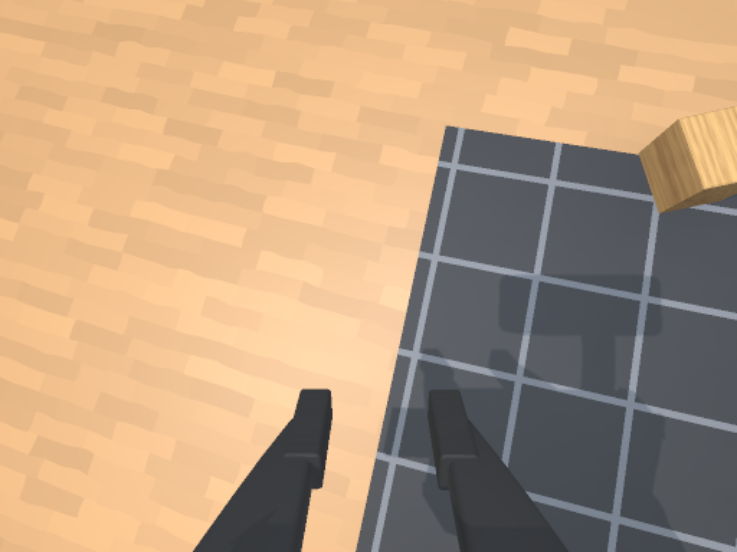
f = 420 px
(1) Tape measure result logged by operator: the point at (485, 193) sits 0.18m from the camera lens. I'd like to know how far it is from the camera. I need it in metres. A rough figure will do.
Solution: 0.18m
